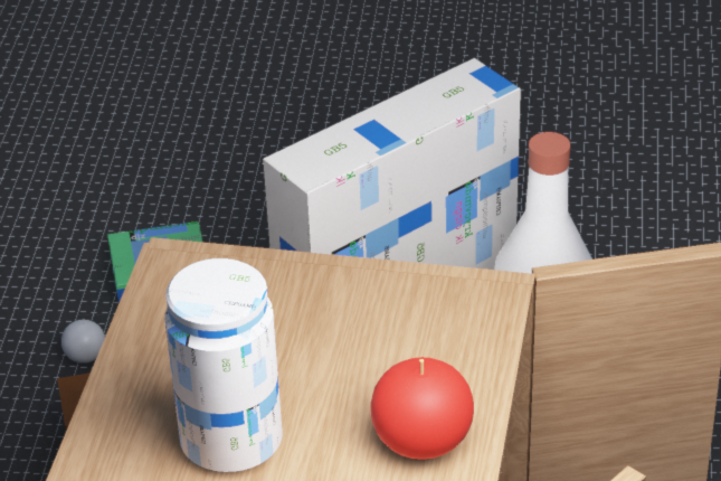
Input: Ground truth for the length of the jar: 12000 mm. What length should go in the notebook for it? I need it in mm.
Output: 12000 mm can't be right. It looks like about 132 mm.
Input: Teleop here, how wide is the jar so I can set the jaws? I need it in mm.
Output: 61 mm
